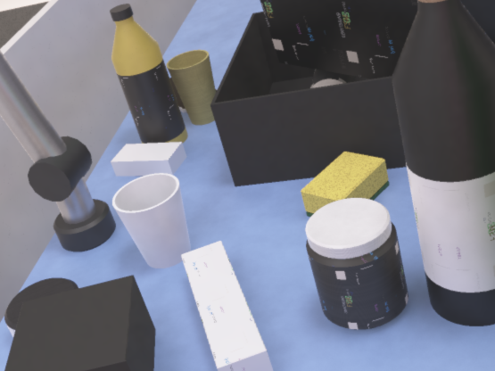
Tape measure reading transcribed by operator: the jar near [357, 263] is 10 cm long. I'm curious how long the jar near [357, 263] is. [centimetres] 10
